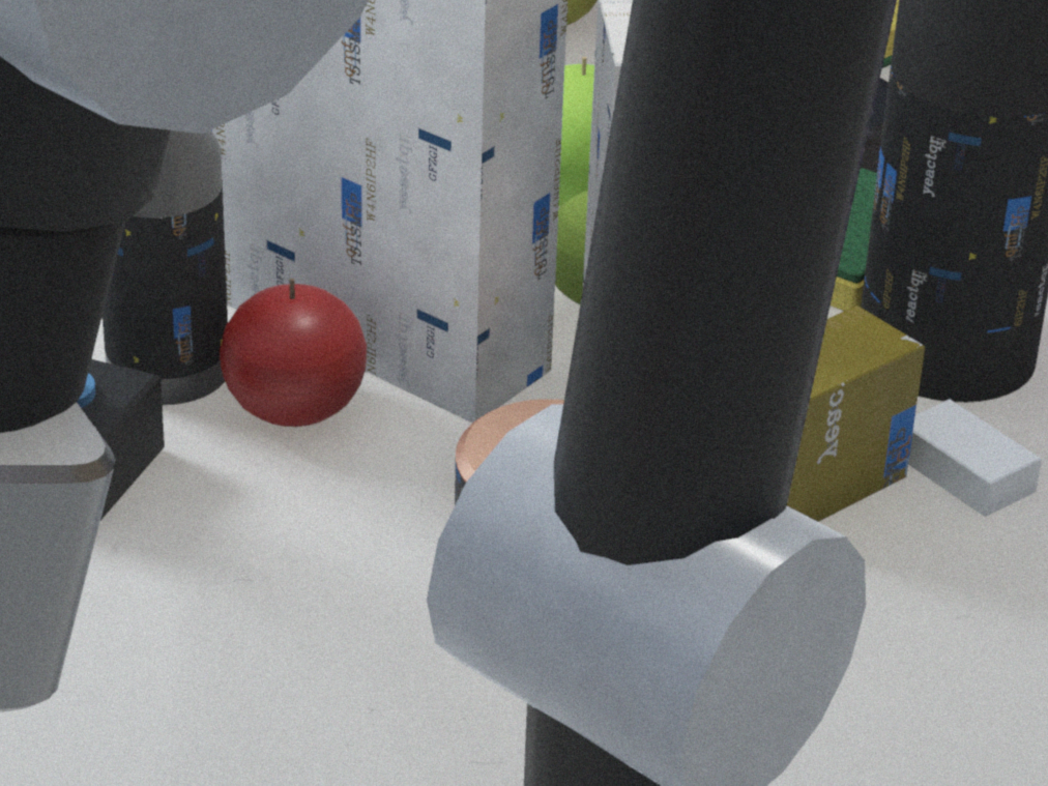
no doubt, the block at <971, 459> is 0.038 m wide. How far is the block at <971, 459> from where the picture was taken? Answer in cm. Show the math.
True size ≈ 3.8 cm (as stated)
Edges: (949, 492), (992, 427)
Size in pixels = sqrt((992 - 949)^2 + (492 - 427)^2) = 78 px
Focal length ≈ 2500 px
Depth = focal length * true size / size in pixels = 2500 * 3.8 / 78 = 121.8 cm
